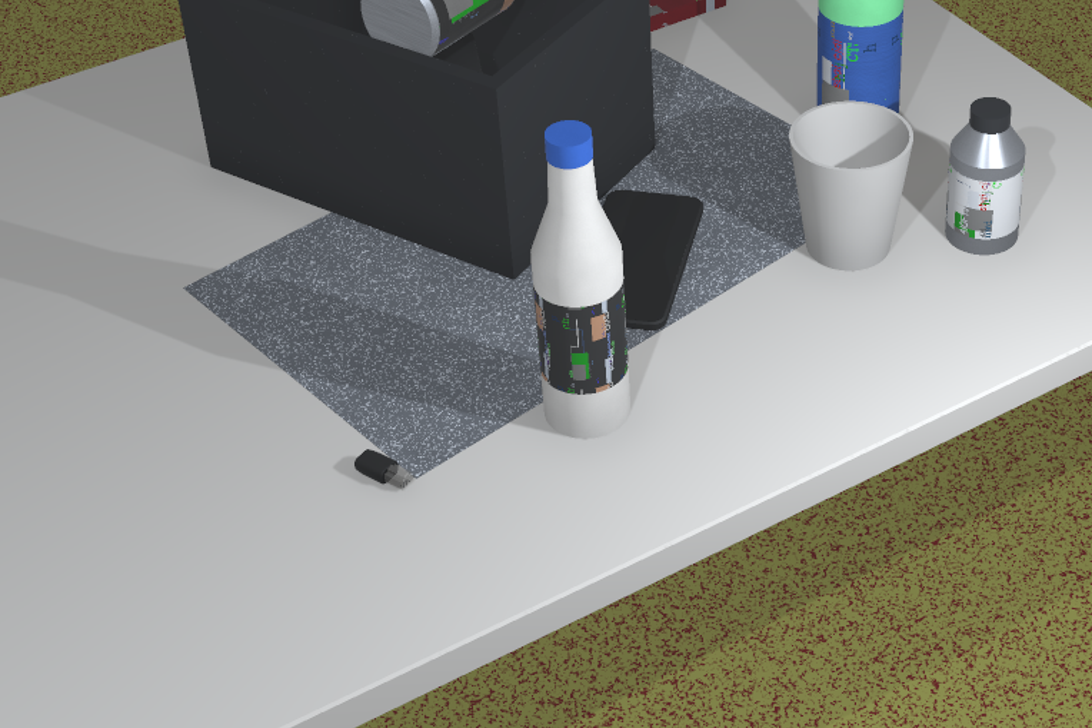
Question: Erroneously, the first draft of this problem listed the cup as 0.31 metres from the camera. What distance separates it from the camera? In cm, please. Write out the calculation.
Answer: Actual size ≈ 7.6 cm
Endpoints: (798, 185), (902, 185)
Size in pixels = 902 − 798 = 104 px
Focal length ≈ 2120 px
Distance = focal length × actual size / size in pixels = 2120 × 7.6 / 104 = 154.9 cm
